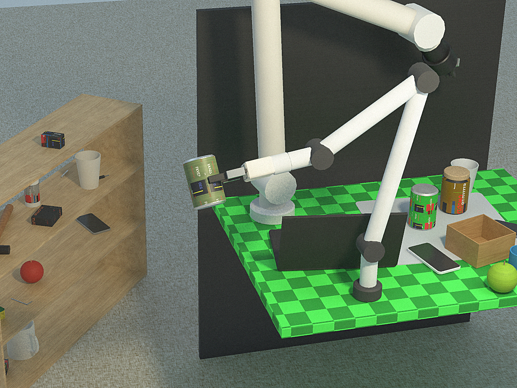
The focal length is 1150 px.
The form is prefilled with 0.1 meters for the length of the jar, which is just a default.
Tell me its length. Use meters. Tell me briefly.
Roughly 0.14 meters.

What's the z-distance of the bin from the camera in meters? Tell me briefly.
Looks like 3.08 meters.

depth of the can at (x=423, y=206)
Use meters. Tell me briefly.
Maybe 3.08 meters.

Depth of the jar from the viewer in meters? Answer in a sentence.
The camera is 3.16 meters from the jar.

